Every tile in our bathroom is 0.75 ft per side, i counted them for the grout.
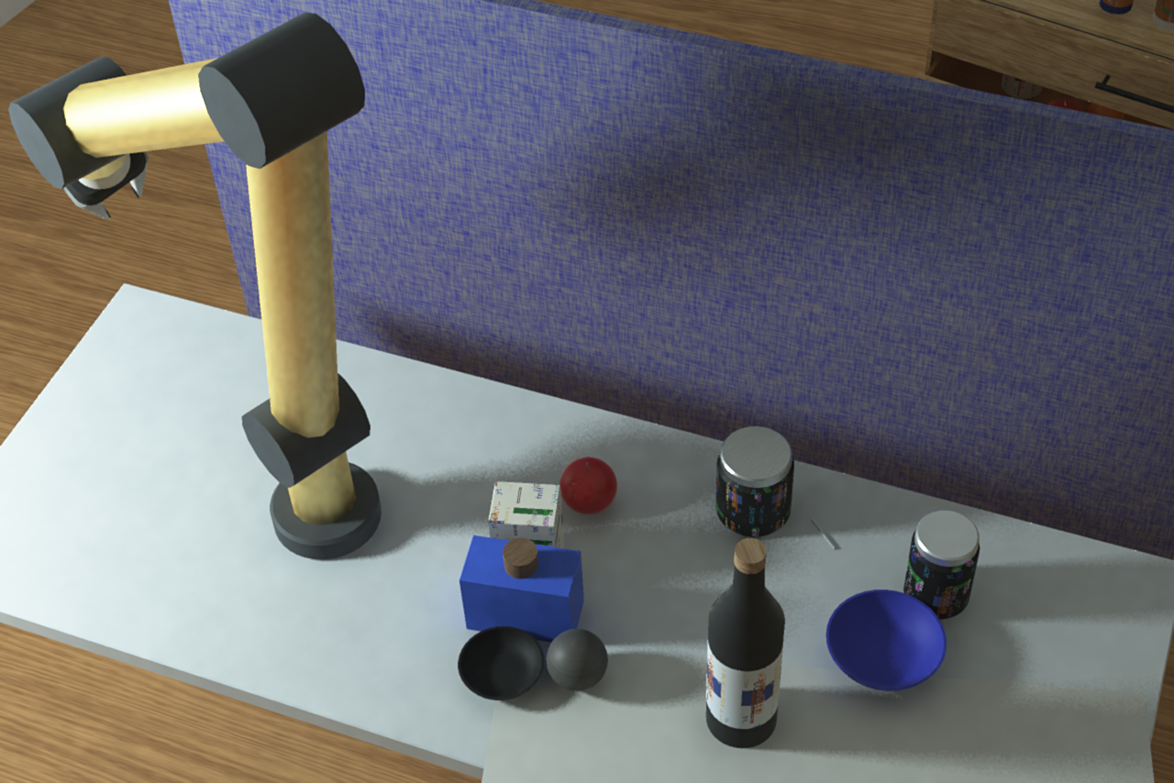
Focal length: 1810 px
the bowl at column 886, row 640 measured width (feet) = 0.4
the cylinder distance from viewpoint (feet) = 6.4
